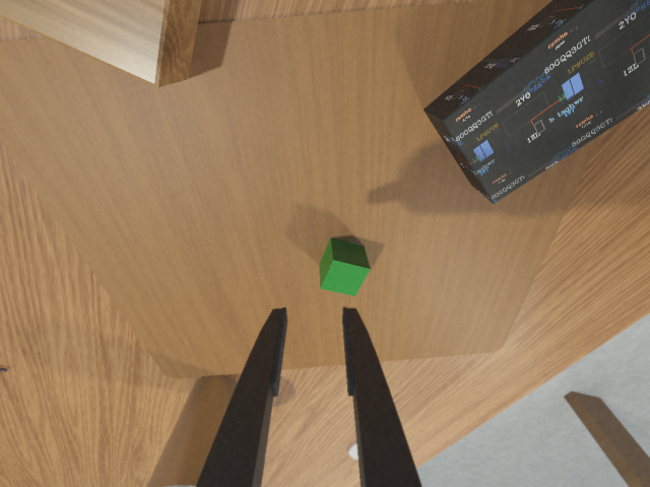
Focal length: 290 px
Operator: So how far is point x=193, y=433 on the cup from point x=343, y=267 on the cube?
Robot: 238 millimetres.
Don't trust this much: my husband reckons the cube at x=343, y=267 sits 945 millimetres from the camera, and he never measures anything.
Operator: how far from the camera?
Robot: 222 millimetres.
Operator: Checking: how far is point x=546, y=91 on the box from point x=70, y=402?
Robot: 573 millimetres.
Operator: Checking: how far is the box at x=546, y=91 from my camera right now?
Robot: 154 millimetres.
